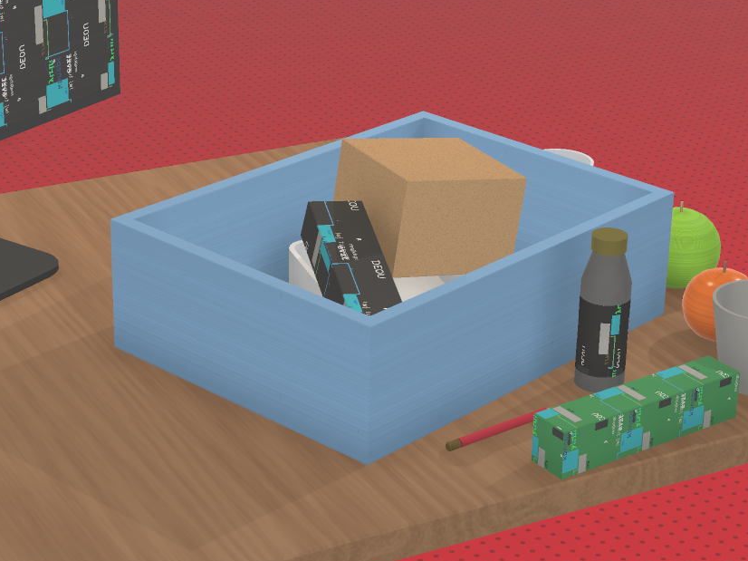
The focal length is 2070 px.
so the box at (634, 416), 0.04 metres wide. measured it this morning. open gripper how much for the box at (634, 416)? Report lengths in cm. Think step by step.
Actual span = 4.0 cm (as stated)
So the width is 4.0 cm.
